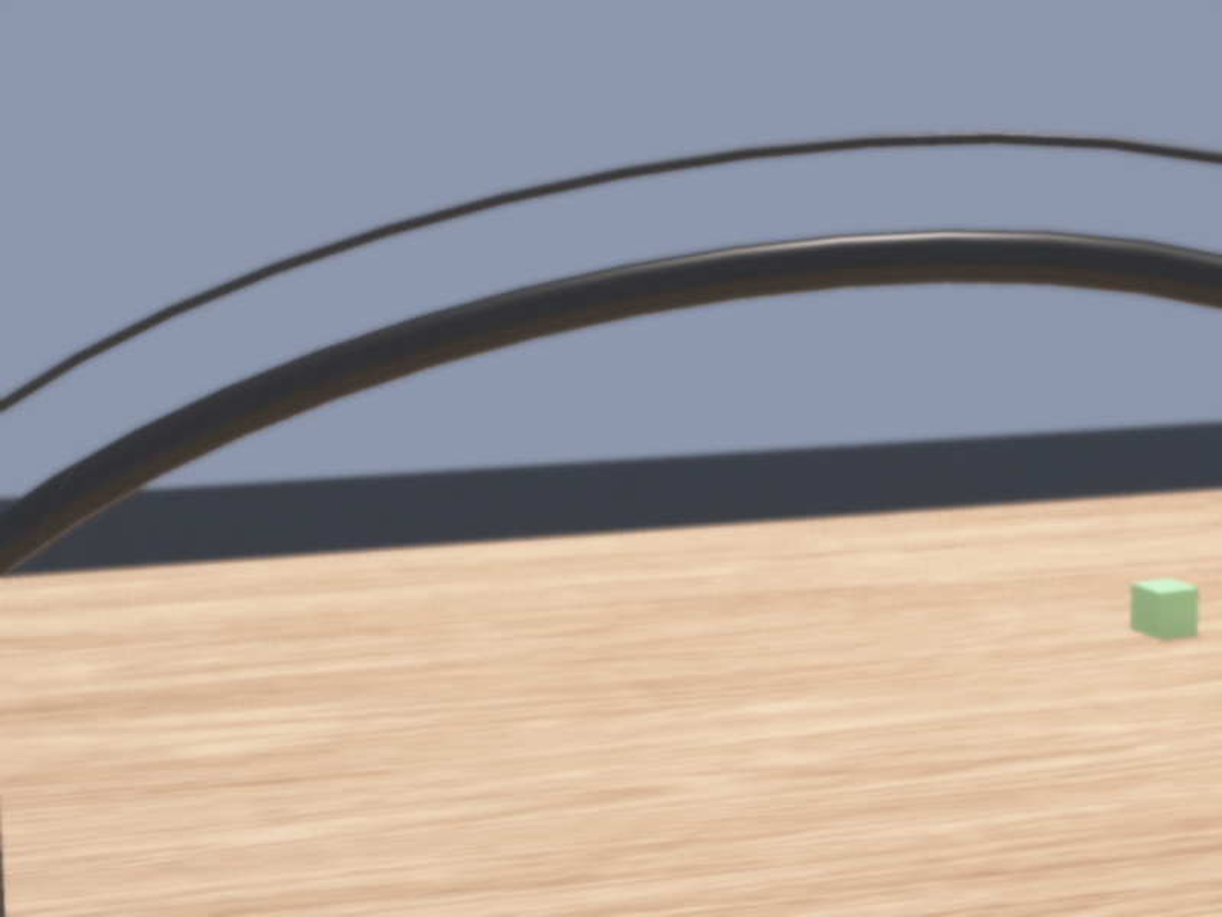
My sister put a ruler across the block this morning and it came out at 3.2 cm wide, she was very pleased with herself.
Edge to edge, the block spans 3.2 cm.
